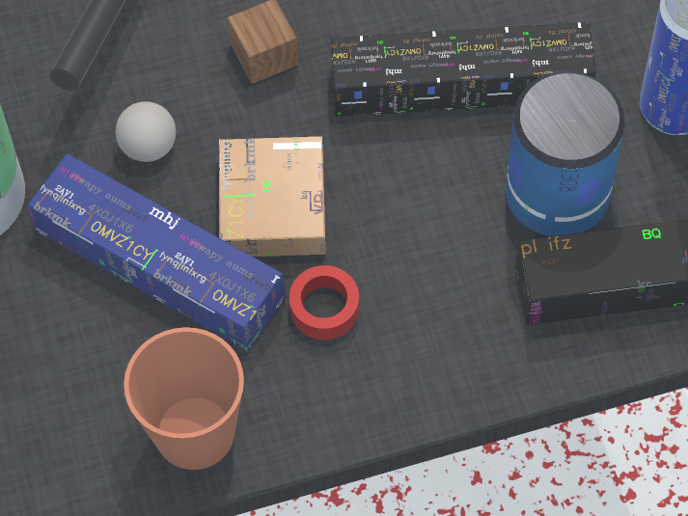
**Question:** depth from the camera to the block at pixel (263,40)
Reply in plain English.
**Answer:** Approximately 1.53 m.

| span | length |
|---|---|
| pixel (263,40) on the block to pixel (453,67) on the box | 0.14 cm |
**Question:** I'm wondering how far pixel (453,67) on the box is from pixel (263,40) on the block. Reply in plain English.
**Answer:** It looks closer to 0.14 m, so I'd double-check that 0.14 cm.

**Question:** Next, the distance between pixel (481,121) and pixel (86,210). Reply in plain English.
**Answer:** I'd say 0.29 m.

